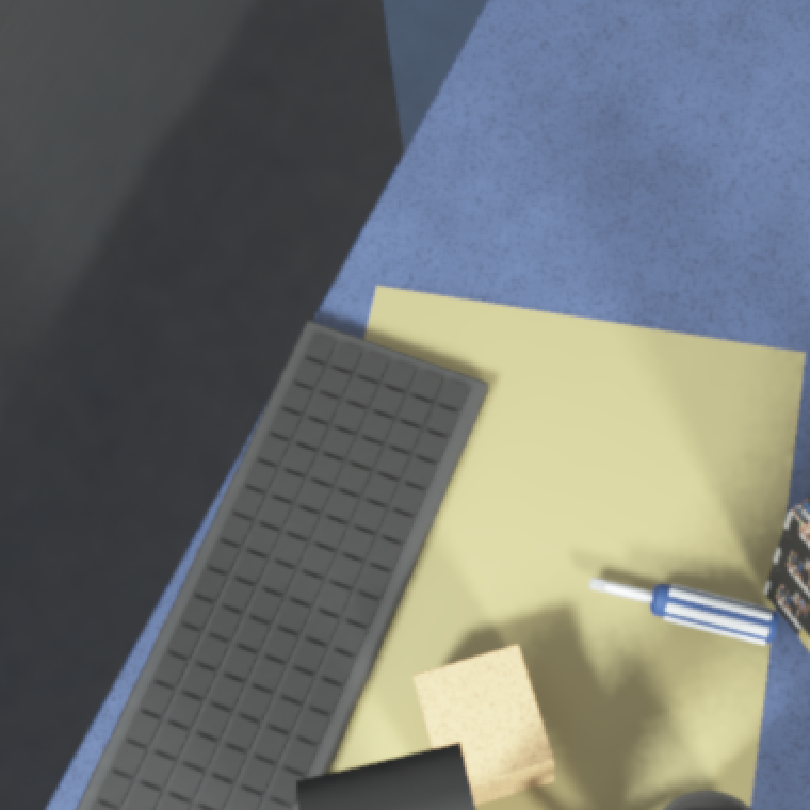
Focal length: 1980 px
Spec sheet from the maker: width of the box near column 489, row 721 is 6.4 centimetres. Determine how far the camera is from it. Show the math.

Actual size = 6.4 cm (given)
Edges: (431, 744), (537, 711)
Size in pixels = sqrt((537 - 431)**2 + (744 - 711)**2) = 111 px
Depth = focal length * actual size / size in pixels = 1980 * 6.4 / 111 = 114.2 cm
